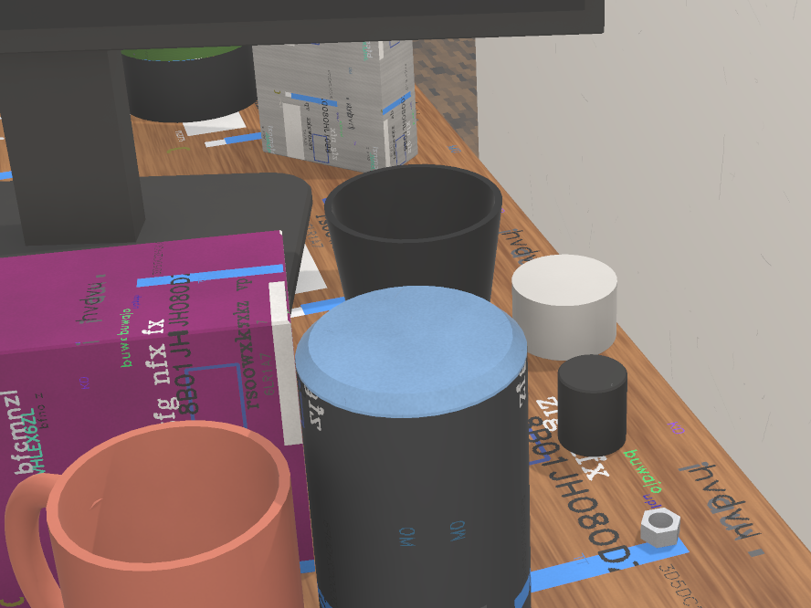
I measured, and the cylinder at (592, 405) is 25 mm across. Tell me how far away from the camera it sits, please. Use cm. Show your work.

Physical size = 2.5 cm (as stated)
Edges: (558, 405), (626, 405)
Apparent size = 626 - 558 = 68 px
Focal length ≈ 1420 px
Distance from the camera = focal length × physical size / apparent size = 1420 × 2.5 / 68 = 52.2 cm
